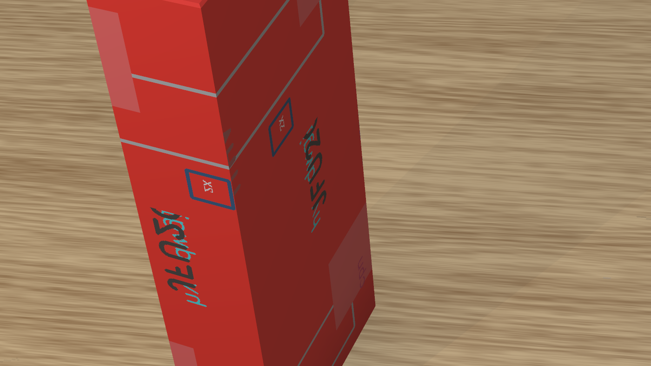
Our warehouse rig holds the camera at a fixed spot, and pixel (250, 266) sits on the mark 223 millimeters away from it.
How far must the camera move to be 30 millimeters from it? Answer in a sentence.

That comes to 193 millimeters.

